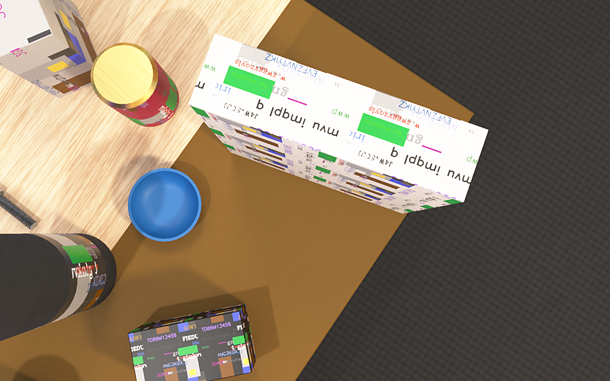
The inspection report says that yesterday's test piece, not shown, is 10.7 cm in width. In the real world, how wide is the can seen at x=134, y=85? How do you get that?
Distance ≈ 65.9 cm
Endpoints: (111, 107), (158, 64)
Apparent span = sqrt((158 - 111)^2 + (107 - 64)^2) = 64 px
Focal length ≈ 670 px
True span = distance * apparent span / focal length = 65.9 * 64 / 670 = 6.3 cm
